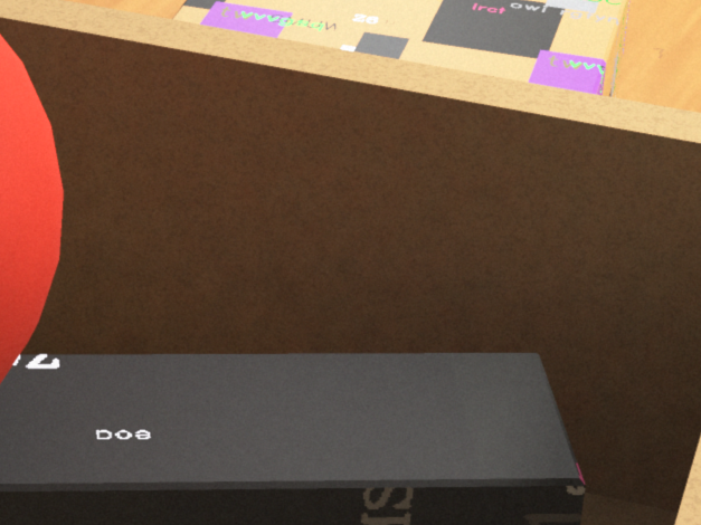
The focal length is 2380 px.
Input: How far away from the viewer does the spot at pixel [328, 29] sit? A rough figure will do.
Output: Around 19 inches.
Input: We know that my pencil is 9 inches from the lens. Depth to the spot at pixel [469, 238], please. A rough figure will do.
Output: Maybe 16 inches.
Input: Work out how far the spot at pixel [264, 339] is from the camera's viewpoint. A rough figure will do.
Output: Approximately 17 inches.
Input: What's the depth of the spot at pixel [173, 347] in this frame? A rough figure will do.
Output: 17 inches, roughly.
